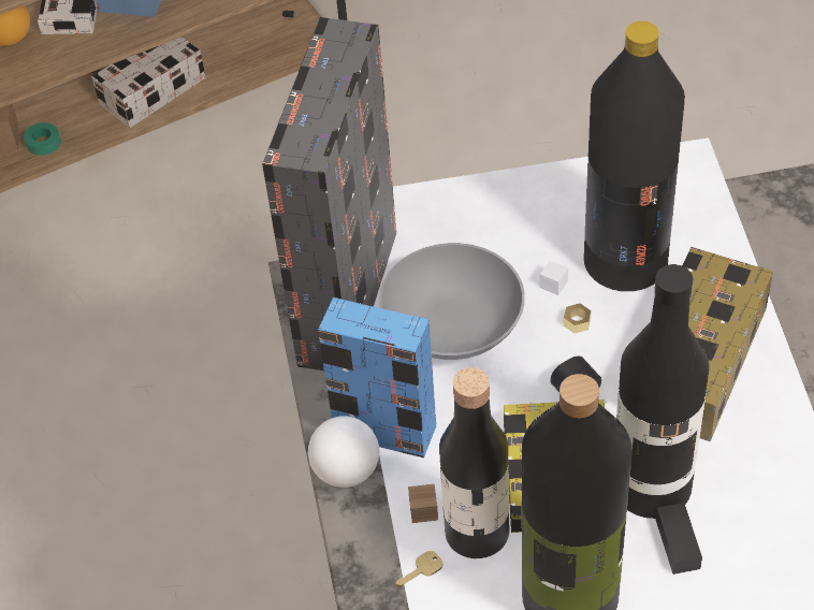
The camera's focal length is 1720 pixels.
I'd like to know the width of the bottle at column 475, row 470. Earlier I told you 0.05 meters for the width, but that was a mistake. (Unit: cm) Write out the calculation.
Distance ≈ 147.6 cm
Edges: (440, 462), (508, 462)
Apparent size = 508 − 440 = 68 px
Physical size = distance × apparent size / focal length = 147.6 × 68 / 1720 = 5.8 cm
